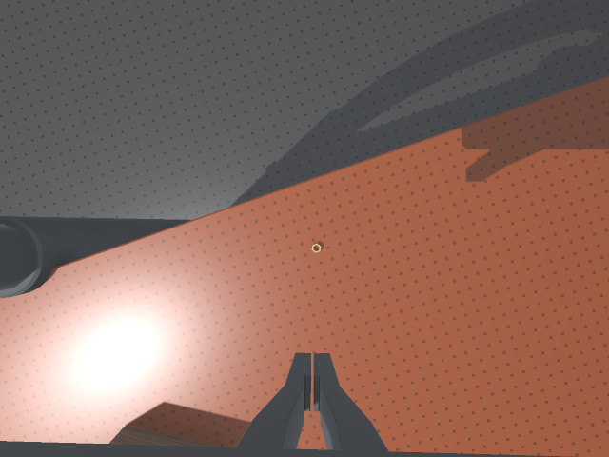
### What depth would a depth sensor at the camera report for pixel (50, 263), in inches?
Approximately 14.7 inches.

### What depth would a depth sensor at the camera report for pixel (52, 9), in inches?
Looks like 47.9 inches.

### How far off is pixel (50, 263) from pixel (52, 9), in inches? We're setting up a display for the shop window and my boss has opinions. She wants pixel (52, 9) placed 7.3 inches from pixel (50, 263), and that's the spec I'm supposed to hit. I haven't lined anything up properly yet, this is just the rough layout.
Just about 53.4 inches.

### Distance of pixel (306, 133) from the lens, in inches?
It's 47.5 inches away.

